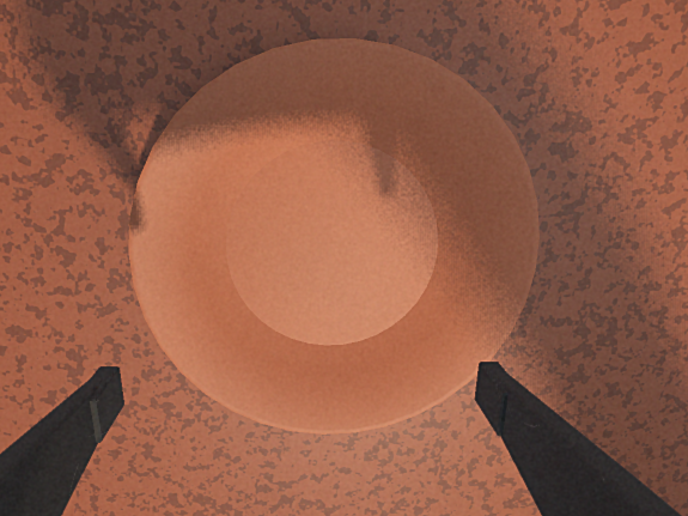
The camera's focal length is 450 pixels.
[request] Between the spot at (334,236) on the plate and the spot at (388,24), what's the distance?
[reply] 102 mm
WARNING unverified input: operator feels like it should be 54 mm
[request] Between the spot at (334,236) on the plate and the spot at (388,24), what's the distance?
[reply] 102 mm
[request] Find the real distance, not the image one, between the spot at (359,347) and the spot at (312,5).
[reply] 172 mm
